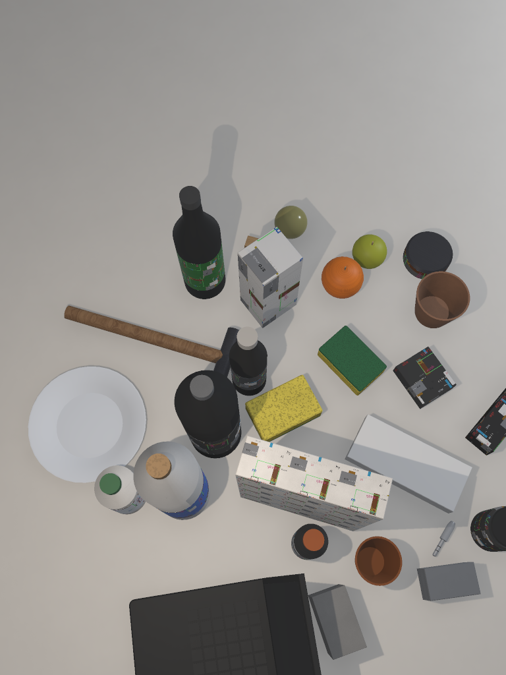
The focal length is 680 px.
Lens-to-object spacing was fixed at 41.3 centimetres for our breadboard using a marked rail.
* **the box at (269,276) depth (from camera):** 103.9 centimetres
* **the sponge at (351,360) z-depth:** 116.7 centimetres
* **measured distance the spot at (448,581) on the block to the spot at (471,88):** 95.9 centimetres
